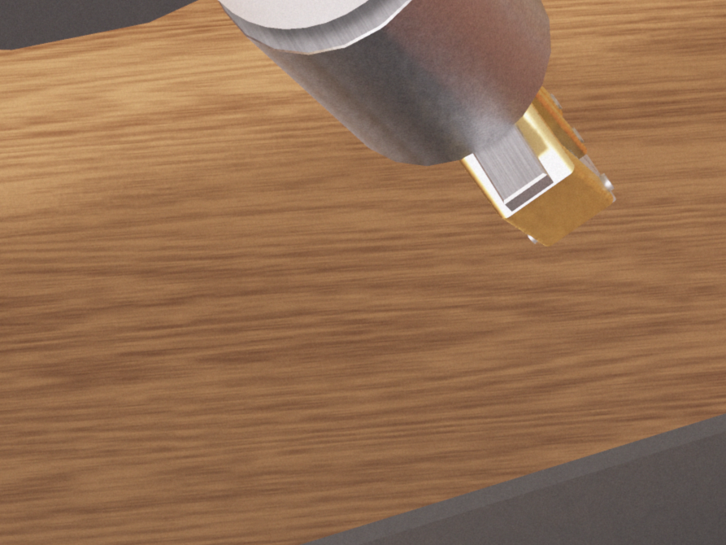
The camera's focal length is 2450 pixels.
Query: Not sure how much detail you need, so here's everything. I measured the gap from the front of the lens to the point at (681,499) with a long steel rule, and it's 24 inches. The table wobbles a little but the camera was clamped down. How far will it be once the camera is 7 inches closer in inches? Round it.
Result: Going by the figure you gave, it's 17 inches.
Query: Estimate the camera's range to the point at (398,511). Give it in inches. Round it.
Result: The depth is 29 inches.
